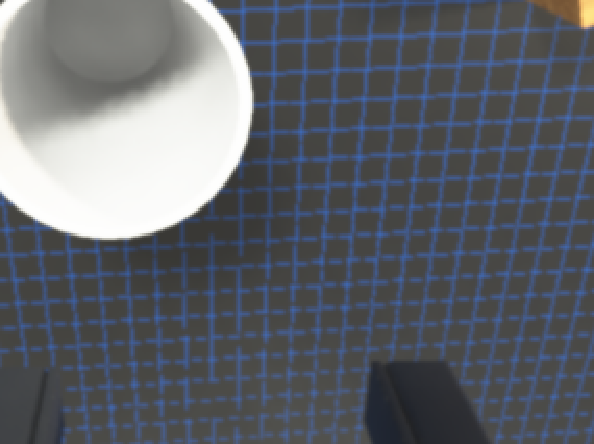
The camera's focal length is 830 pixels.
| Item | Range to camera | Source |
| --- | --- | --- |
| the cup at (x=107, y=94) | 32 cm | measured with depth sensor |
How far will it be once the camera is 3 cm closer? 29 cm.
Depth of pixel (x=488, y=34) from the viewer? 35.8 cm.
